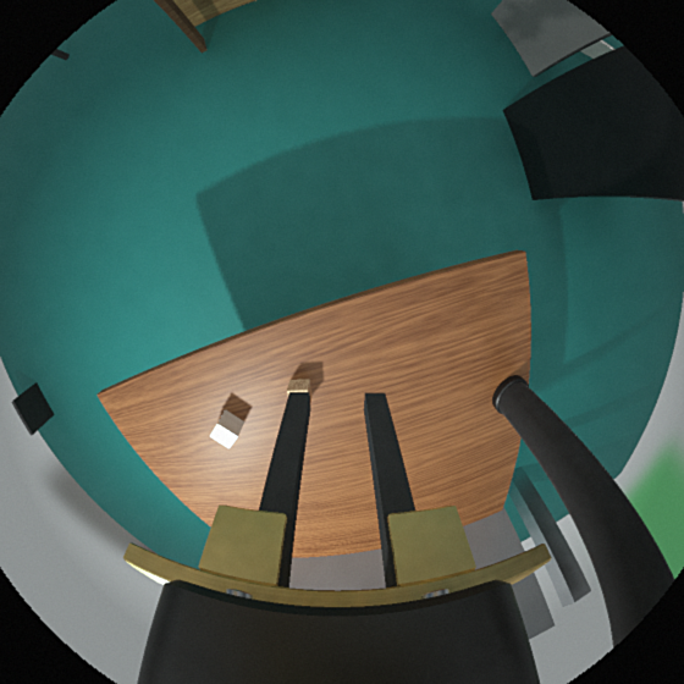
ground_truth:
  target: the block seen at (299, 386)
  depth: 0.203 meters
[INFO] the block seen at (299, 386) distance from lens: 0.203 meters
